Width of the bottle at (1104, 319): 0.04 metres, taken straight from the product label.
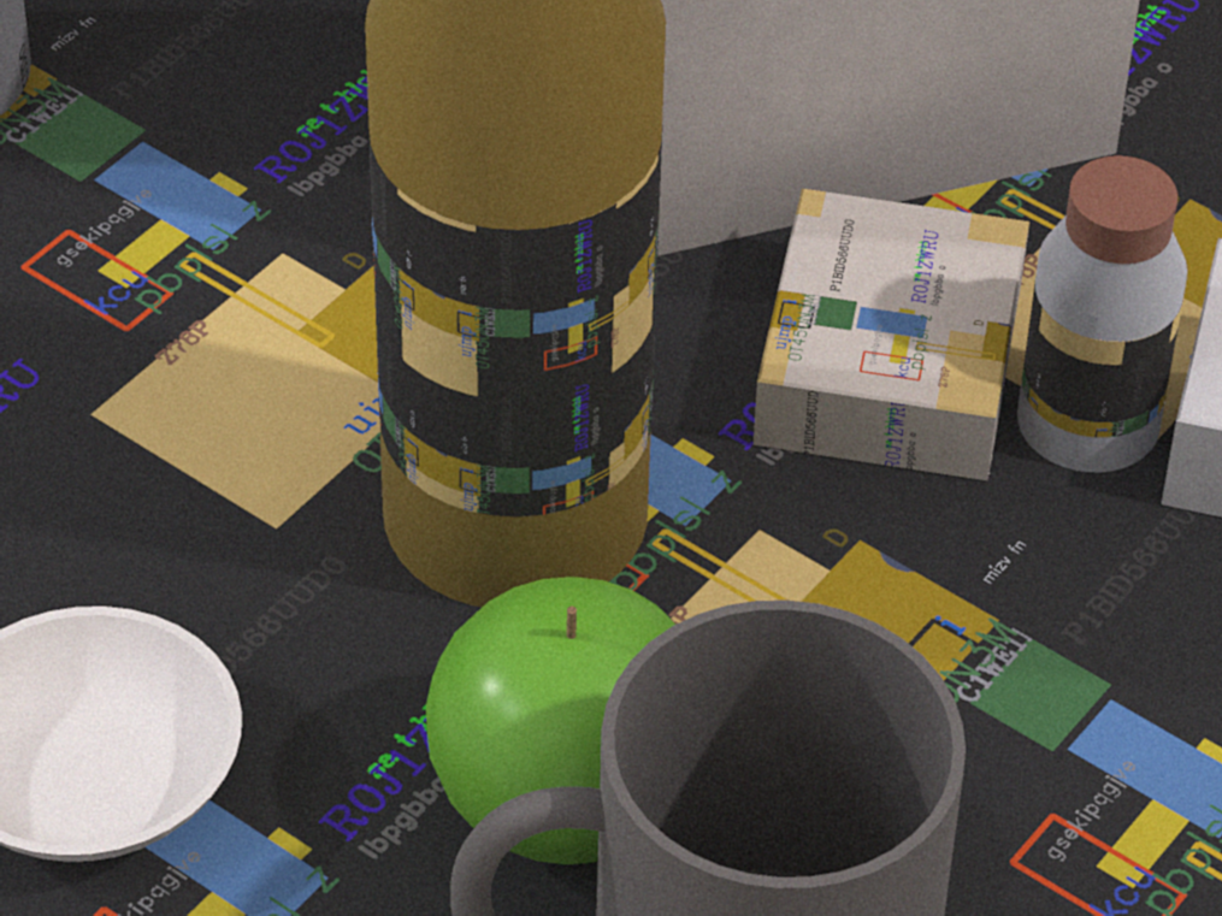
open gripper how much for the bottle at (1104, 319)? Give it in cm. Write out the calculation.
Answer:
Real size: about 4.0 cm (from the question)
No estimate is needed, so the answer is 4.0 cm.
